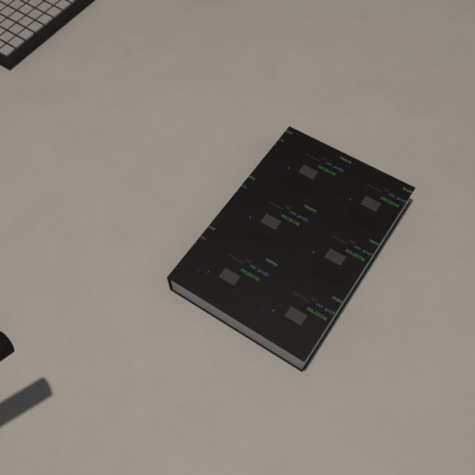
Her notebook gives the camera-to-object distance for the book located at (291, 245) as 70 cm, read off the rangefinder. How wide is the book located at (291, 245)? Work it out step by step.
Distance from the camera ≈ 70.0 cm (given)
Edges: (230, 199), (359, 281)
Apparent size = sqrt((359 - 230)^2 + (281 - 199)^2) = 153 px
Focal length ≈ 620 px
Actual size = distance from the camera * apparent size / focal length = 70.0 * 153 / 620 = 17.3 cm
